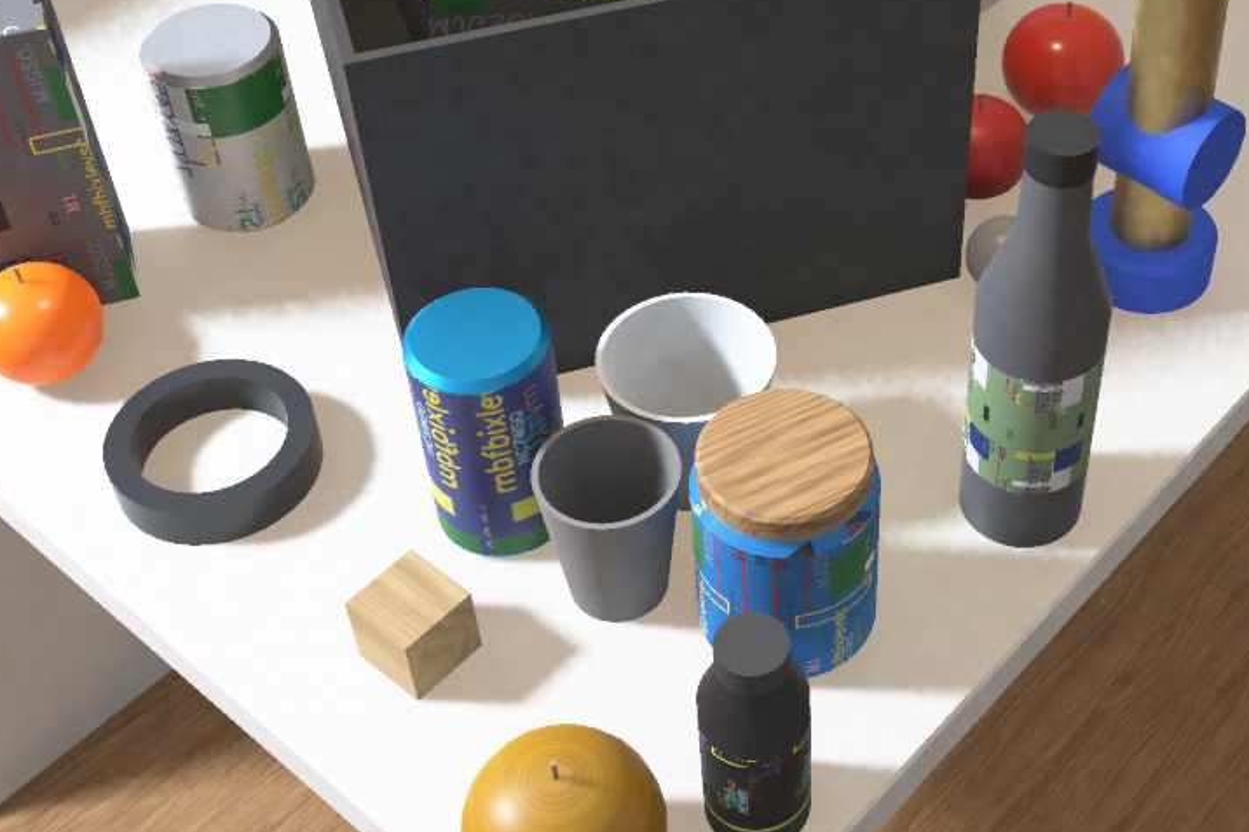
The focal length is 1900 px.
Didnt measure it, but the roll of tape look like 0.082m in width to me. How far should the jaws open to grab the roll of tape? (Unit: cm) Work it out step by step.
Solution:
Depth ≈ 92.1 cm
Endpoints: (112, 486), (314, 418)
Size in the image = sqrt((314 - 112)^2 + (486 - 418)^2) = 213 px
Real size = depth * size in the image / focal length = 92.1 * 213 / 1900 = 10.3 cm
